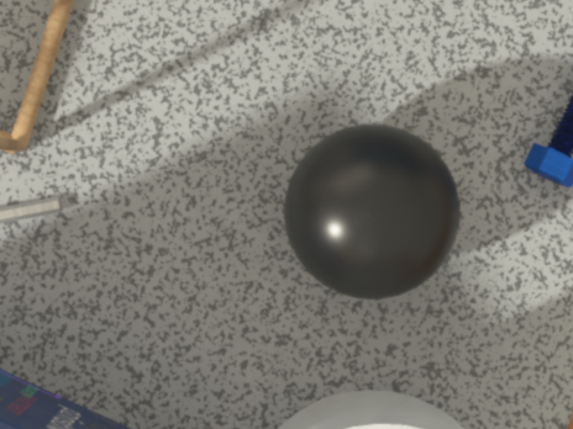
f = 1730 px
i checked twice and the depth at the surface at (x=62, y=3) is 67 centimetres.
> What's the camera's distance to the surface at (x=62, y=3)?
67 centimetres
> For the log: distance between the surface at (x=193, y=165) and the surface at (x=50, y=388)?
10.4 centimetres
